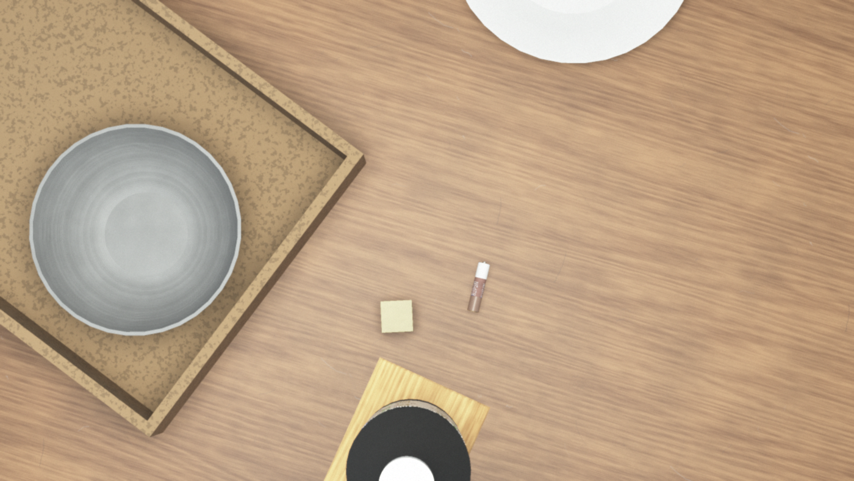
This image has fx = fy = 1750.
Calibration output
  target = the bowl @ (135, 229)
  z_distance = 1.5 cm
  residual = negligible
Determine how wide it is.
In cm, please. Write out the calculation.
1.5 cm can't be right, so I'll go by the picture.
Depth ~ 149.9 cm
Edges: (29, 229), (240, 229)
Span in the image = 240 - 29 = 211 px
Actual span = depth * span in the image / focal length = 149.9 * 211 / 1750 = 18.1 cm
